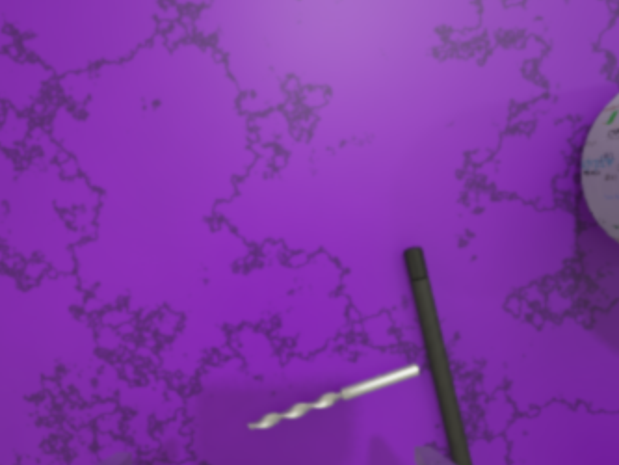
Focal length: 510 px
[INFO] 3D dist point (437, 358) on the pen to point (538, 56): 13 cm
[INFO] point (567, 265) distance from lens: 21.8 cm
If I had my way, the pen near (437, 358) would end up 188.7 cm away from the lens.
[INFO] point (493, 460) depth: 22.6 cm
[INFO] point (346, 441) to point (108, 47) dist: 19.5 cm
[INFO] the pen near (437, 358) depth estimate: 21.2 cm
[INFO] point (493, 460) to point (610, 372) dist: 6.3 cm
